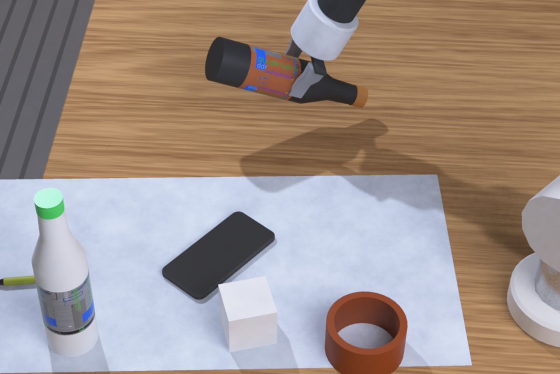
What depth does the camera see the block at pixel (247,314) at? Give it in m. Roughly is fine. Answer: 1.3
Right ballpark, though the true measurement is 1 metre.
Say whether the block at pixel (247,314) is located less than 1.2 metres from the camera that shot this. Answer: Yes
